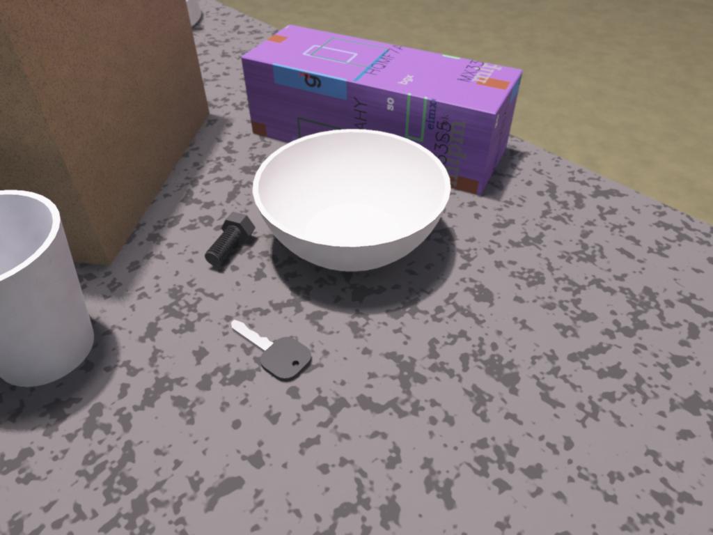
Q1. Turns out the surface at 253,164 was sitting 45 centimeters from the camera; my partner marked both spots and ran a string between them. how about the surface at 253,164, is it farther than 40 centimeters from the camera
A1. yep

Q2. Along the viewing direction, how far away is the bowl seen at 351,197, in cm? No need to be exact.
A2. Depth: 40 centimeters.

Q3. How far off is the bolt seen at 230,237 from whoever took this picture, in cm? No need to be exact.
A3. 37 centimeters.

